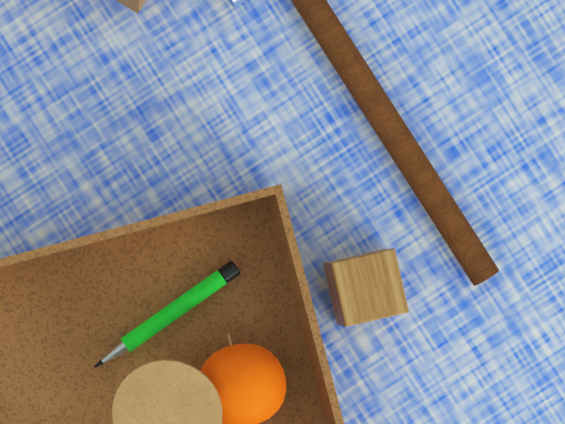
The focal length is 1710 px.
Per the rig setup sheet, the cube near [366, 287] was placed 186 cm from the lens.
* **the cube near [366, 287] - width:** 8 cm
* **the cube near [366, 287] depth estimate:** 186 cm
